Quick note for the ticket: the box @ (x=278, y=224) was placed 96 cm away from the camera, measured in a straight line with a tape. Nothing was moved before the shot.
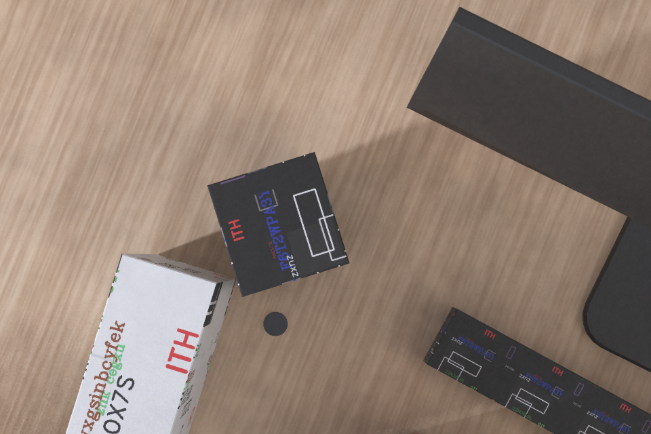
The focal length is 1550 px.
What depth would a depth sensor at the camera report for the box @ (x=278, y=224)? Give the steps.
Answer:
Depth ≈ 96.0 cm (from the question)
So the depth is 96.0 cm.
